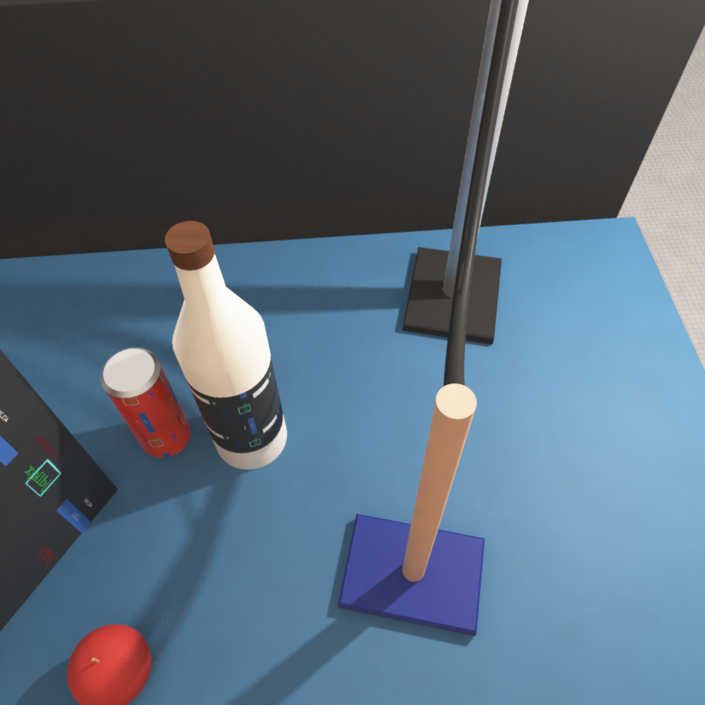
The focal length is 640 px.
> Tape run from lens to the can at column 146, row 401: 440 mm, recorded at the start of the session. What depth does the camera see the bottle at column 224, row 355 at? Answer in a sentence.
The bottle at column 224, row 355 has a depth from the camera of 382 mm.
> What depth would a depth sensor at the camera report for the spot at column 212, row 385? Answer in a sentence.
The depth at the spot at column 212, row 385 is 399 mm.
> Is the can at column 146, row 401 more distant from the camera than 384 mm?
yep
